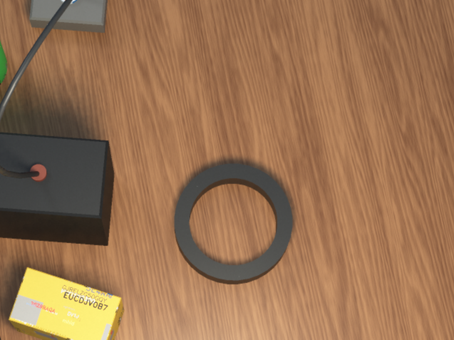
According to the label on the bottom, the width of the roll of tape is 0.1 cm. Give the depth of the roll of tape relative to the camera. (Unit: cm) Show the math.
0.1 cm can't be right, so I'll go by the picture.
True size ≈ 10.1 cm
Edges: (174, 224), (291, 224)
Apparent size = 291 - 174 = 117 px
Focal length ≈ 1770 px
Distance from the camera = focal length × true size / apparent size = 1770 × 10.1 / 117 = 152.8 cm
